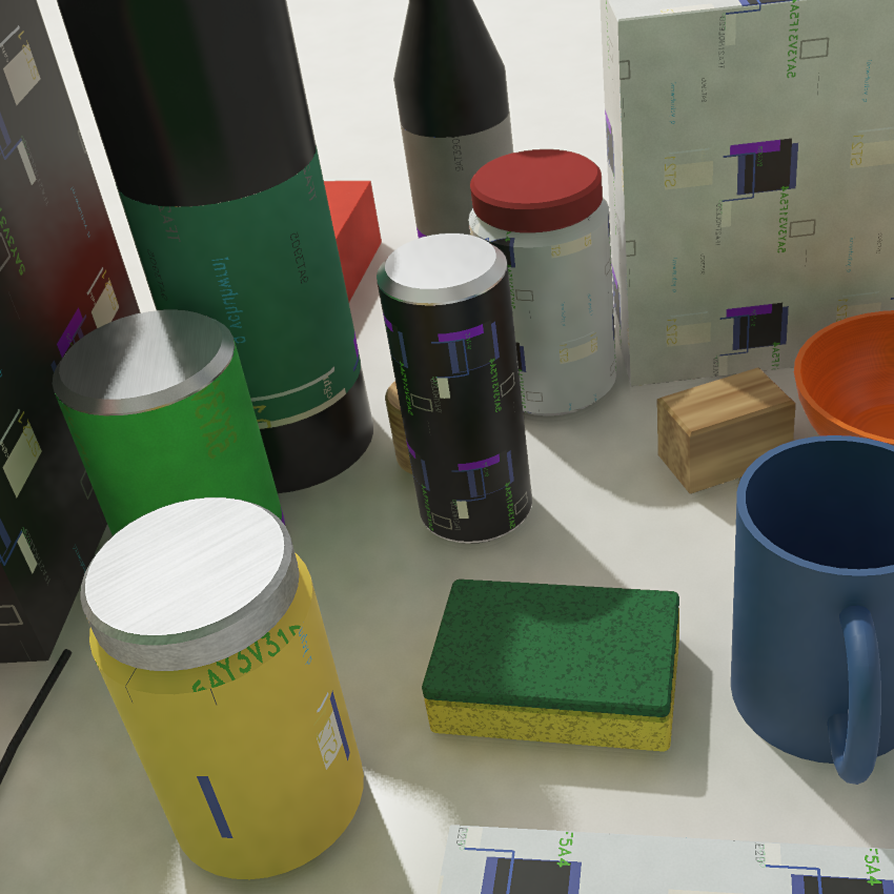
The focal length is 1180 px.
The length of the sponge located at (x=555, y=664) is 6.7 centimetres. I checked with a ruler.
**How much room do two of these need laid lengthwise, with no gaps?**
13.4 centimetres

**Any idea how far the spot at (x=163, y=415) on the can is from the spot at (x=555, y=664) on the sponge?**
13.1 centimetres

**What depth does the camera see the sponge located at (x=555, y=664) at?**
31.9 centimetres

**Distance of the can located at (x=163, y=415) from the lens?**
33.3 centimetres

